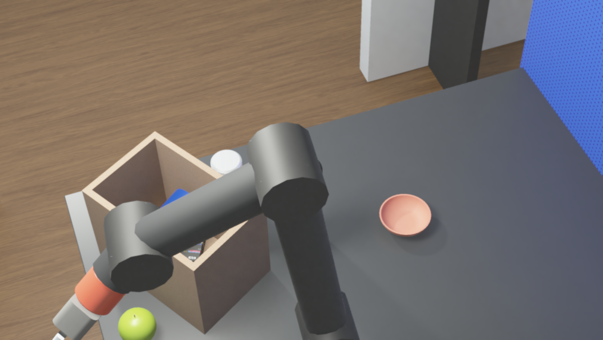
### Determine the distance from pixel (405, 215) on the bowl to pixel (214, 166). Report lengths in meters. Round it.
0.4

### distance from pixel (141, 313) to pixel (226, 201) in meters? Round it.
0.6

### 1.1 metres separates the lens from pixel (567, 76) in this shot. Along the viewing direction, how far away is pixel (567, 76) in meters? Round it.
1.1

